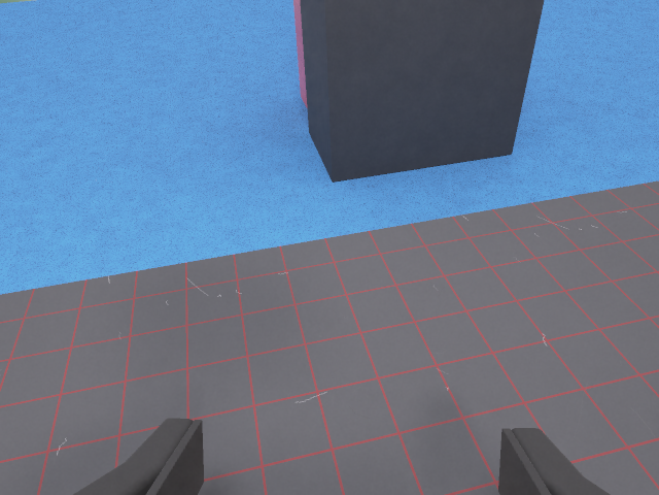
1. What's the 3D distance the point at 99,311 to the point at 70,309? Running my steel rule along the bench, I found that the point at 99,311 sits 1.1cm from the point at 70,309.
1.1cm
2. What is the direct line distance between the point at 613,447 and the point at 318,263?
11cm
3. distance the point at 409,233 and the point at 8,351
15cm
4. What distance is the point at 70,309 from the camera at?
17.8cm
